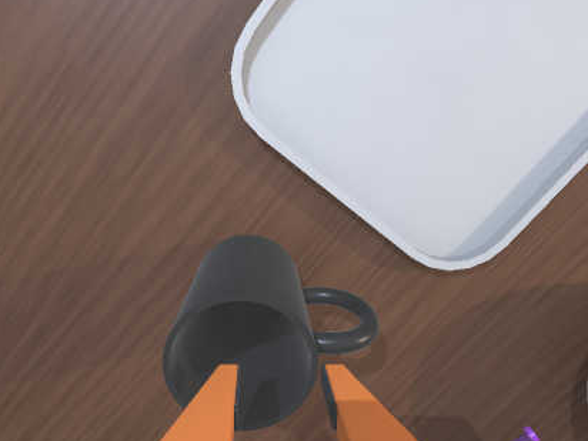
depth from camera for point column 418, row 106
Depth: 0.225m.
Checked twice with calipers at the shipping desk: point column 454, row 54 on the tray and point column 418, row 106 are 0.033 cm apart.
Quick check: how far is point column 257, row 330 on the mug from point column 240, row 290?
Straight line: 0.1m.
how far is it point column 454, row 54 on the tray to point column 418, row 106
It looks closer to 0.033m, so I'd double-check that 0.033 cm.
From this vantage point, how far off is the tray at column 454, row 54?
Roughly 0.22m from the viewpoint.
